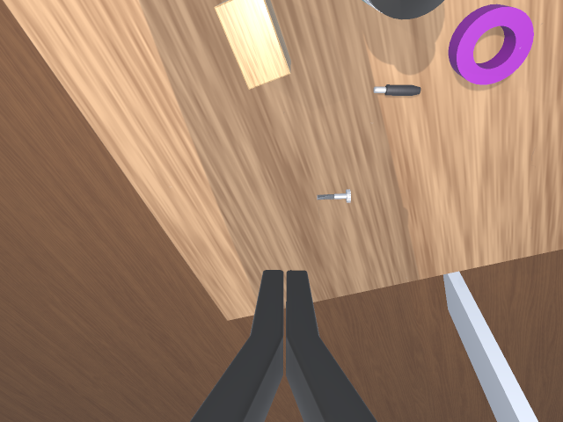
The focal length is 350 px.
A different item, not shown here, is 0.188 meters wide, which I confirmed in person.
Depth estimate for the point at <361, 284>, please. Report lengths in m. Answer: approx. 0.473 meters
